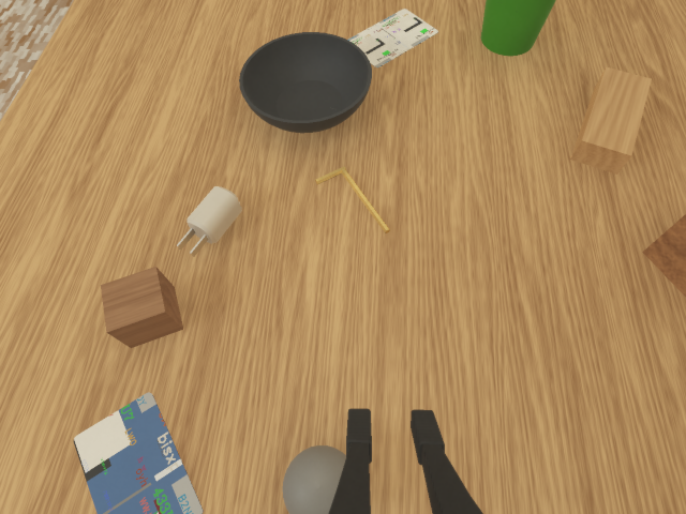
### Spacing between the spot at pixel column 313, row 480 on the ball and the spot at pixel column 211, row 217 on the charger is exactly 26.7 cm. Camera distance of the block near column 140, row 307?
Roughly 39.6 cm

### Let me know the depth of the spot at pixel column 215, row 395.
Roughly 40.3 cm

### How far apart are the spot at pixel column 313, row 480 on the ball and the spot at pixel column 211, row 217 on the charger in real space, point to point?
26.7 cm

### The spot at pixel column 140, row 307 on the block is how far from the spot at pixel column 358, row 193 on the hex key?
Roughly 25.1 cm

